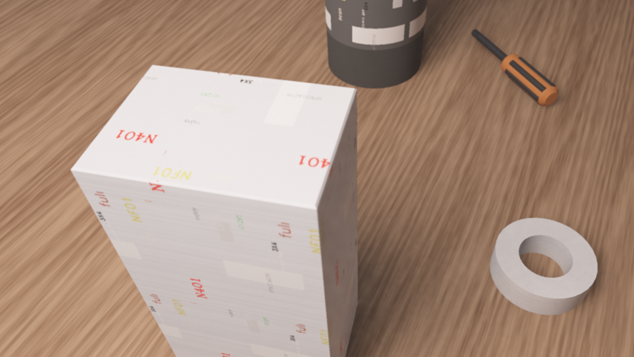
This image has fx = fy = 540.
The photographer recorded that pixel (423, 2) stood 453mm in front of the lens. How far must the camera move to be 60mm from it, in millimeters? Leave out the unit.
393
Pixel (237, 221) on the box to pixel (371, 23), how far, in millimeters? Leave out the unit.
299
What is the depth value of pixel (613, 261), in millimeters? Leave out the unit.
350
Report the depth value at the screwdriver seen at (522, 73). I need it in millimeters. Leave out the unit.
467
